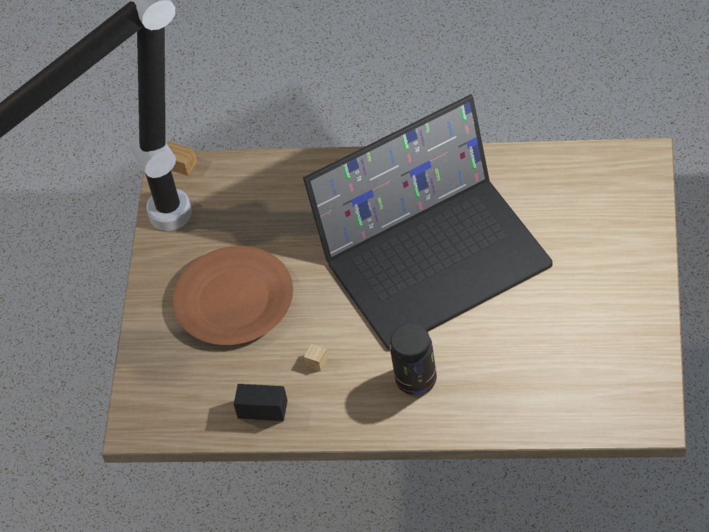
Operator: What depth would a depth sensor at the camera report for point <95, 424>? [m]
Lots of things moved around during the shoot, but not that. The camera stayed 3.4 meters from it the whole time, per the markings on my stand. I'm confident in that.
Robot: The camera is 3.4 meters from point <95, 424>.
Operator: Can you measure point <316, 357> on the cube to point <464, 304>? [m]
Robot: Straight line: 0.21 meters.
